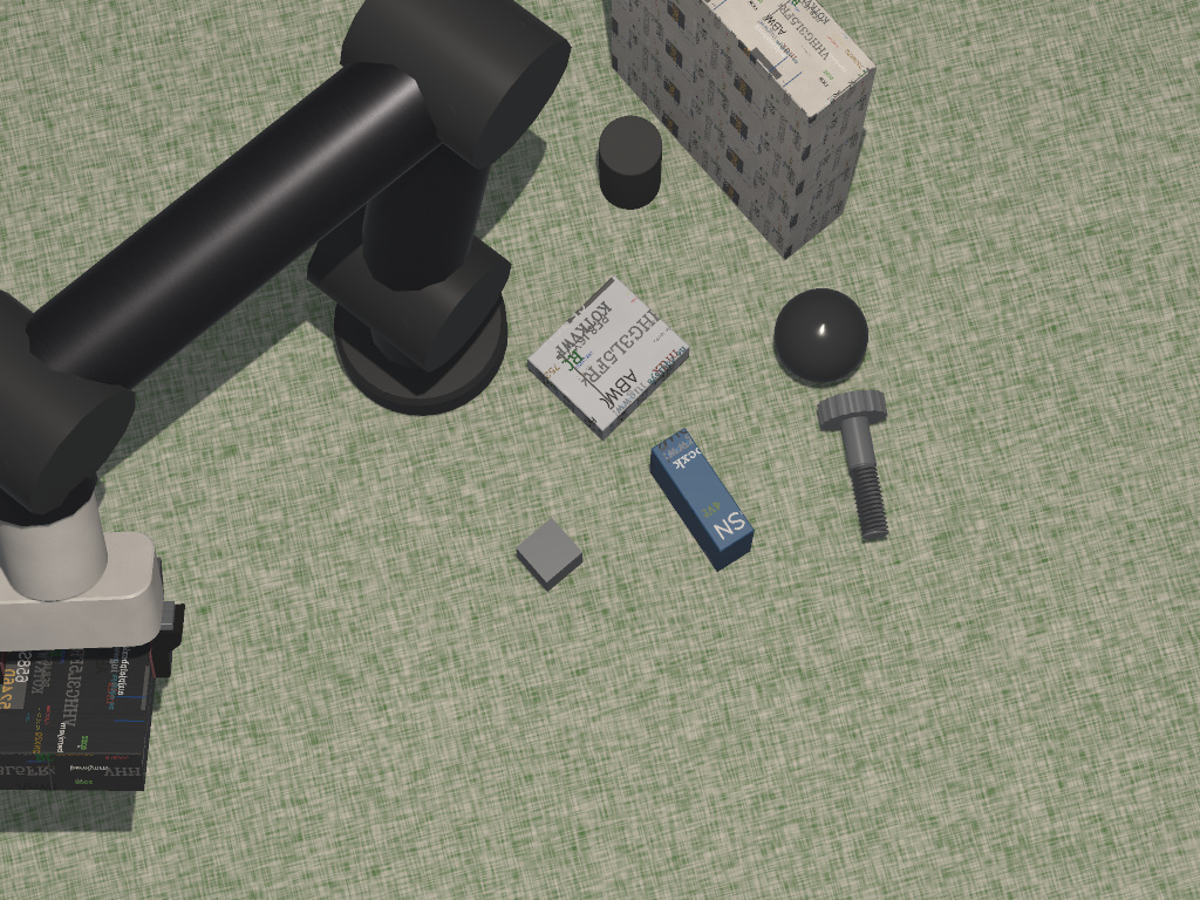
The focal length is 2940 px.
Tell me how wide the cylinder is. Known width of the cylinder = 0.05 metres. 0.05 metres
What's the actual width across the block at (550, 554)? 0.04 metres
